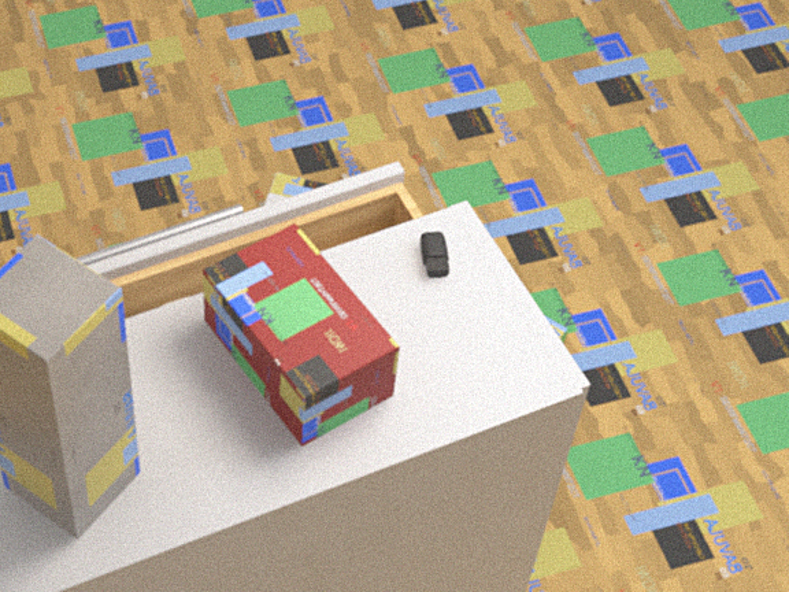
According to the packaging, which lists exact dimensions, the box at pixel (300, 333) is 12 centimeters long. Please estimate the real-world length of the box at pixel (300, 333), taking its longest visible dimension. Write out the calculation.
Actual span = 12.0 cm (given)
No estimate is needed, so the answer is 12.0 cm.
